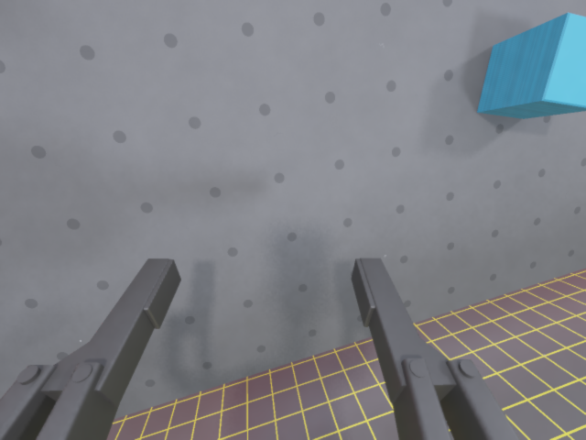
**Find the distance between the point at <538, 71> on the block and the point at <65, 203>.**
0.314 meters.

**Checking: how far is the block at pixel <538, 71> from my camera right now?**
0.155 meters.

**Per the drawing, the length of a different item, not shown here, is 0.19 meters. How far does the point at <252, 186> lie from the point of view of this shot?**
0.179 meters.

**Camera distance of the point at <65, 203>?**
0.16 meters.

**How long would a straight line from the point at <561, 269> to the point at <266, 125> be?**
0.336 meters.

